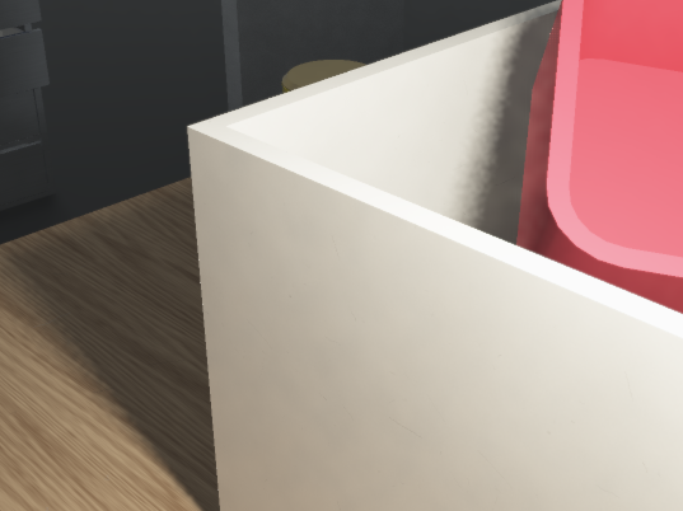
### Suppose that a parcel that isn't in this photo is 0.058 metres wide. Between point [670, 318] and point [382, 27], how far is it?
around 2.333 metres

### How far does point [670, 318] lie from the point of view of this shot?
around 0.329 metres

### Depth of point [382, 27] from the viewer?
around 2.599 metres

